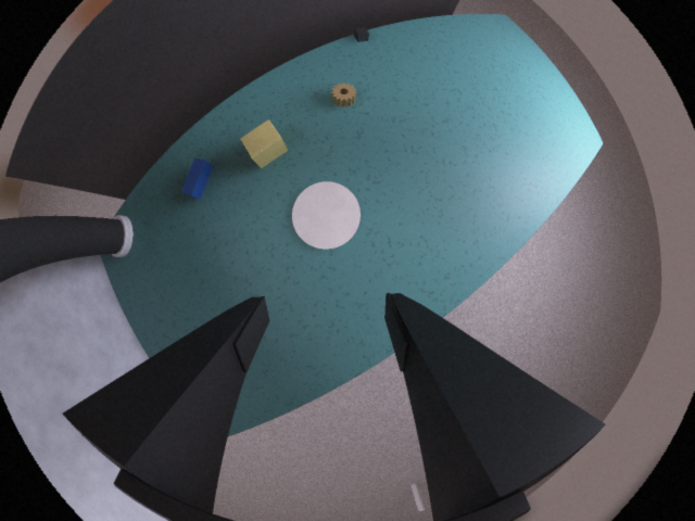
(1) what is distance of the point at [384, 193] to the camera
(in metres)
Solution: 0.342 m.
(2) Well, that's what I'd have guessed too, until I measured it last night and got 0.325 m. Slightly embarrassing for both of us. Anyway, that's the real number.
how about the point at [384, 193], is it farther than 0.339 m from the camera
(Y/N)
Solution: N.
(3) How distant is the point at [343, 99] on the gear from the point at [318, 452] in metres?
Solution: 1.569 m.
